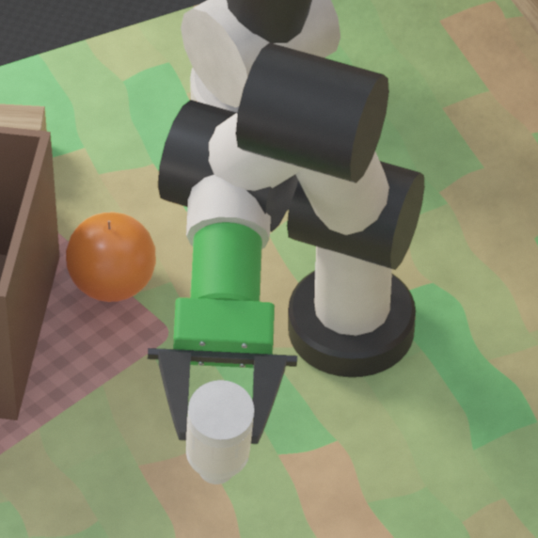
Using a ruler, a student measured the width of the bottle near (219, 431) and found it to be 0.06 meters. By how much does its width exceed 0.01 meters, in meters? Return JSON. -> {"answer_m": 0.05}
